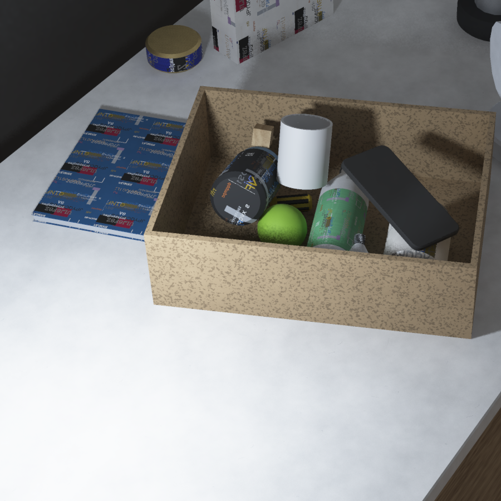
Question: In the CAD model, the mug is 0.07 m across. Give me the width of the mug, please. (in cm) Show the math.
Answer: Actual size = 7.0 cm (from the question)
No estimate is needed, so the answer is 7.0 cm.
